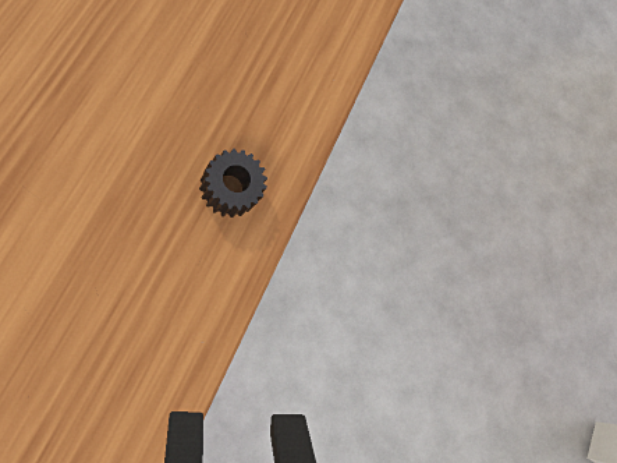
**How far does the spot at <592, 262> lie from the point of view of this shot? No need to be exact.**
Around 136 centimetres

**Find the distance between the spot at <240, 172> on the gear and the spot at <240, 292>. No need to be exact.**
Around 6 centimetres

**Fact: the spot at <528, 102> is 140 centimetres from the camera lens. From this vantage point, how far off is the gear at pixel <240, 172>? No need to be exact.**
Around 27 centimetres

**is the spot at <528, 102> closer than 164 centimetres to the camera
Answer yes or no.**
Yes

